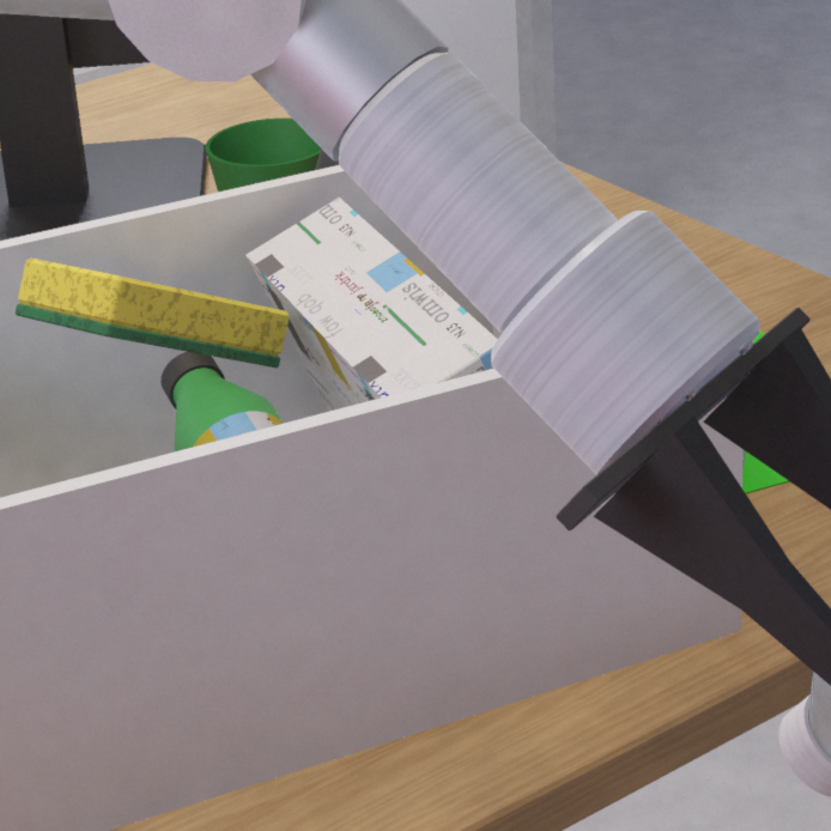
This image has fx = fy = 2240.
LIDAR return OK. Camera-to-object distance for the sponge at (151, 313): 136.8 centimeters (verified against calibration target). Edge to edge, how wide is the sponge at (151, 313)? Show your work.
Depth = 136.8 cm (given)
Edges: (146, 343), (158, 283)
Apparent span = sqrt((158 - 146)^2 + (343 - 283)^2) = 61 px
Real span = depth * apparent span / focal length = 136.8 * 61 / 2240 = 3.7 cm
